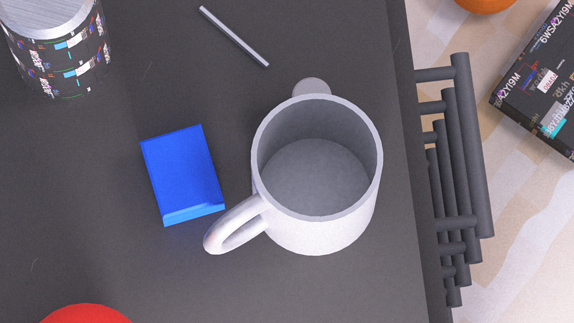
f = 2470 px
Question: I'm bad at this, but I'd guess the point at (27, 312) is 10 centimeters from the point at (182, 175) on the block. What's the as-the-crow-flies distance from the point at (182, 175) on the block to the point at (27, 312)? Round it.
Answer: 11 centimeters.

